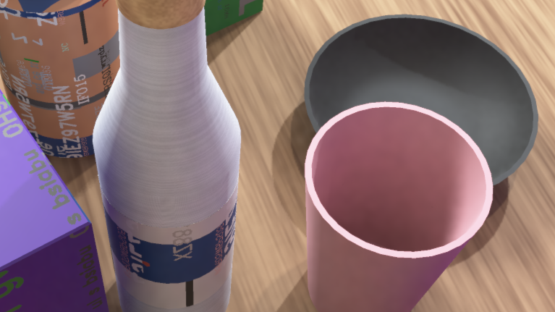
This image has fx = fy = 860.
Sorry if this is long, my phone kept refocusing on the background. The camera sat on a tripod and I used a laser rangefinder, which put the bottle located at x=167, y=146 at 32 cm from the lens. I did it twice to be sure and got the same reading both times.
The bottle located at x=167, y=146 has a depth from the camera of 32 cm.
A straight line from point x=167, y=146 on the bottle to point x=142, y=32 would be 5.2 cm long.
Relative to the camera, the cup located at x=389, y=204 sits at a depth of 46 cm.
